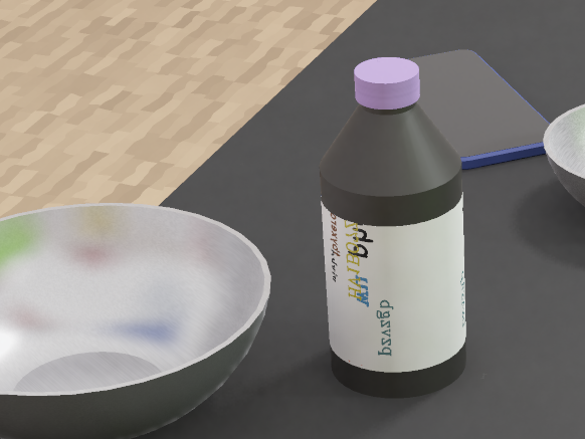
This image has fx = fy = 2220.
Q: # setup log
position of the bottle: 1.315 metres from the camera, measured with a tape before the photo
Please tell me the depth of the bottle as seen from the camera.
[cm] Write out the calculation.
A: Distance from the camera = 131.5 cm (your figure)
Answer: 131.5 cm
